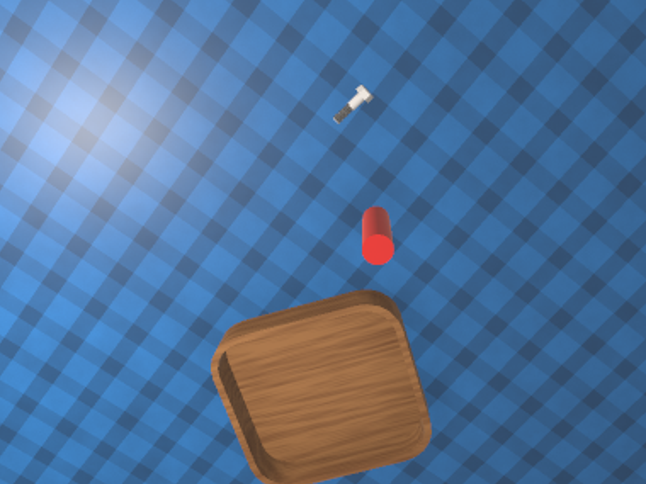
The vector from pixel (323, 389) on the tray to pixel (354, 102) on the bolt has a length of 27 centimetres.
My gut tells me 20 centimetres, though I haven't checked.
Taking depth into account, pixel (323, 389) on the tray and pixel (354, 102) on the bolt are 27 centimetres apart.
